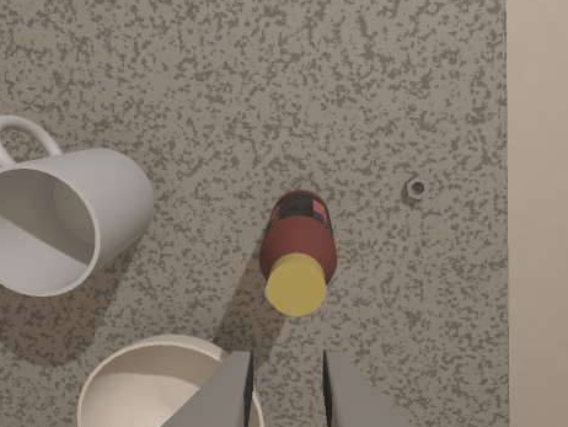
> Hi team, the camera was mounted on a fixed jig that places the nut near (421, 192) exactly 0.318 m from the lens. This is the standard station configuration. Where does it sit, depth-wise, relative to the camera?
0.318 m
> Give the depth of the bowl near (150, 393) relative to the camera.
about 0.366 m
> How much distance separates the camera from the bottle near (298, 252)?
about 0.216 m
